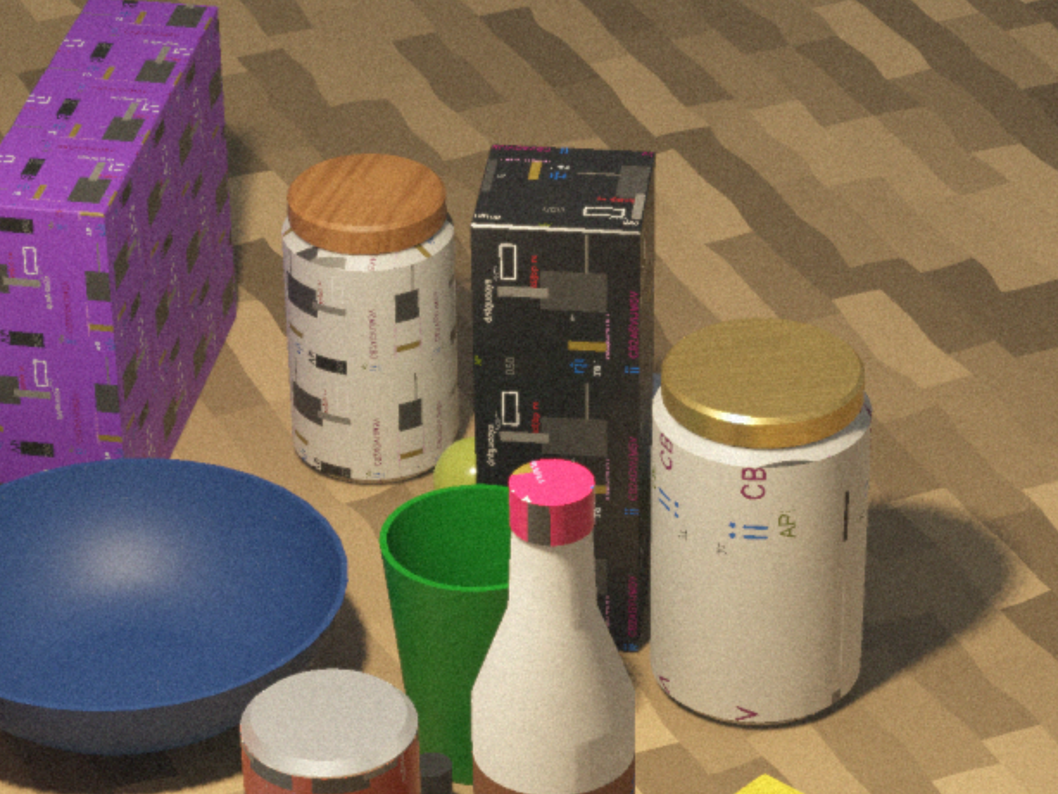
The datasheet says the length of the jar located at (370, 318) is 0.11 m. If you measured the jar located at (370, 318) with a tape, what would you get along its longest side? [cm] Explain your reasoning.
Physical size ~ 11.0 cm (as stated)
There's nothing to calculate: the length is 11.0 cm.
